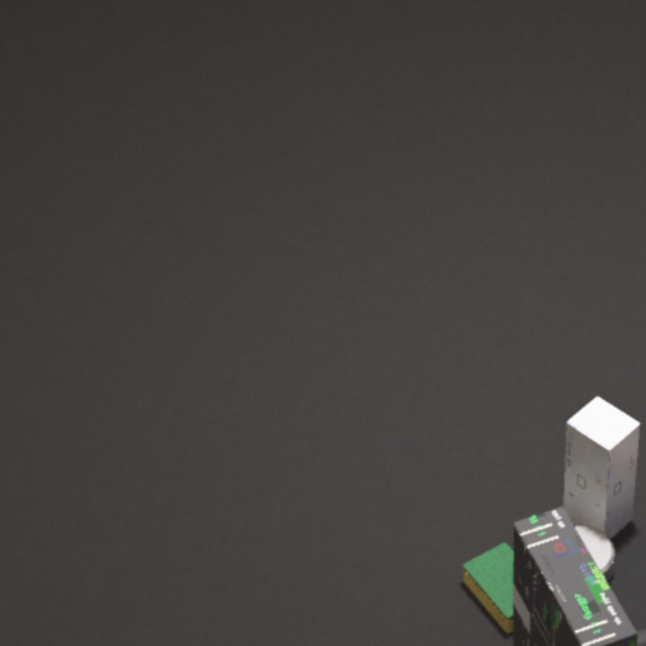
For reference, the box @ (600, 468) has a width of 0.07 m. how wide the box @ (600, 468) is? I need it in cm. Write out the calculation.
Physical span ≈ 7.0 cm (your figure)
There's nothing to calculate: the width is 7.0 cm.
